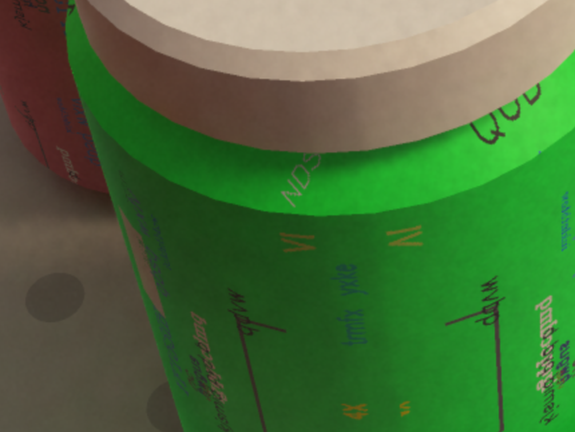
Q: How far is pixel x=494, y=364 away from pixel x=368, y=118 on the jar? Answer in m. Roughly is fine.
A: 0.05 m
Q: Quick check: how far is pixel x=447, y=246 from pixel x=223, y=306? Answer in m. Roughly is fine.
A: 0.03 m
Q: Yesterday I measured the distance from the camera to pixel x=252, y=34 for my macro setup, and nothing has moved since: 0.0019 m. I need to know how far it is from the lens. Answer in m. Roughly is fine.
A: 0.0019 m can't be right. It looks like about 0.17 m.
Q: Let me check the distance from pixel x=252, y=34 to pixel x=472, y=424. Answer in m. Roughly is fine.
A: 0.07 m
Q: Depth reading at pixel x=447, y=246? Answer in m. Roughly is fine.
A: 0.19 m
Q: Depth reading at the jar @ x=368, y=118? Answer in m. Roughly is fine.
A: 0.18 m
